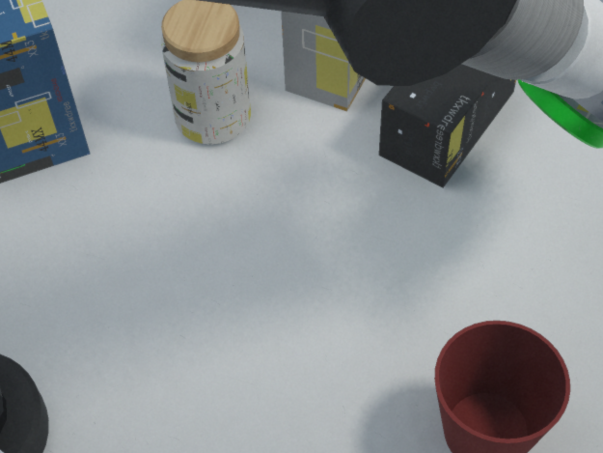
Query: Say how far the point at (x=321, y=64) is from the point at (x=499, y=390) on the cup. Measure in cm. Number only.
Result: 31.9
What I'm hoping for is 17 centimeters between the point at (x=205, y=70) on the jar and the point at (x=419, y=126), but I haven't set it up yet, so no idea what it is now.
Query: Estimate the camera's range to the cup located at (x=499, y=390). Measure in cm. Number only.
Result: 81.6
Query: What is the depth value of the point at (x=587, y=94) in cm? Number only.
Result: 66.2
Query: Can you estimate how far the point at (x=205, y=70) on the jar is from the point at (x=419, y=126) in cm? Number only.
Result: 17.7
